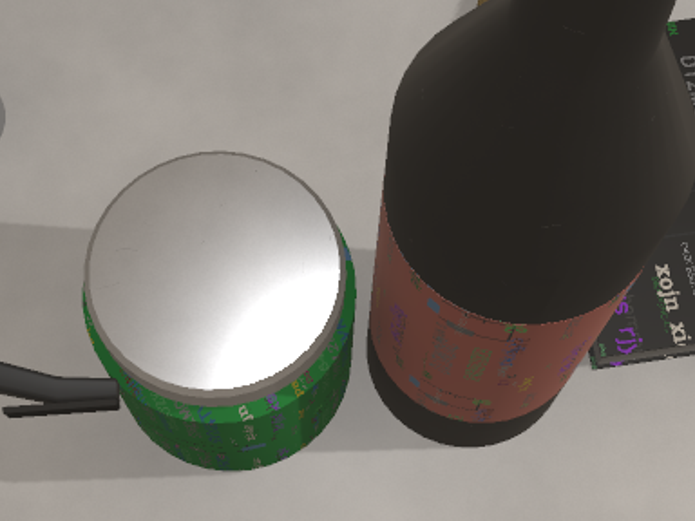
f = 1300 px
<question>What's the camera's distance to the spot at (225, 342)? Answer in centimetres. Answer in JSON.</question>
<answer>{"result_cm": 39.1}</answer>
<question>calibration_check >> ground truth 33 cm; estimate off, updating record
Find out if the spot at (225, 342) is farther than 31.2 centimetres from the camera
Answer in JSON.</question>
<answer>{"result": true}</answer>
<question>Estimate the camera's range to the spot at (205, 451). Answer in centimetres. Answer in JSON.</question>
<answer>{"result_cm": 37.4}</answer>
